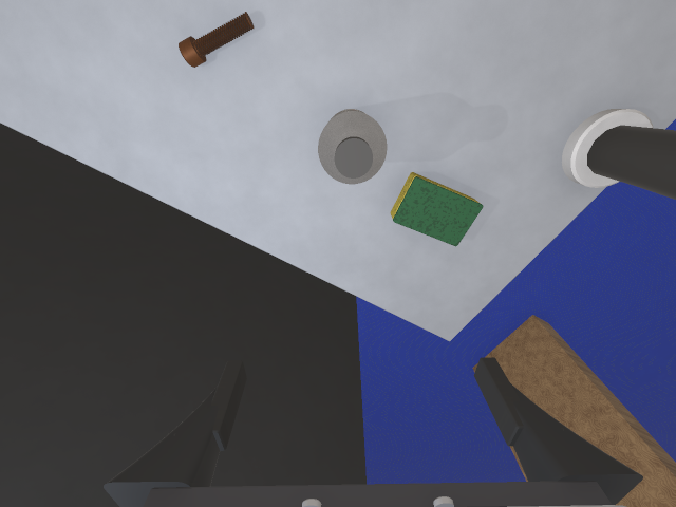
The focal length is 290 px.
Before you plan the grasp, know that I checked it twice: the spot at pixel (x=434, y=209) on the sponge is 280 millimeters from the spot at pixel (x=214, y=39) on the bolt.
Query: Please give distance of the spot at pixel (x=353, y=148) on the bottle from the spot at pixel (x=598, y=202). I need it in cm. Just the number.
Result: 124.2
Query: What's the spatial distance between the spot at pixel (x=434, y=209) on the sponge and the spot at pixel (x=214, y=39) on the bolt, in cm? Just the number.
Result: 28
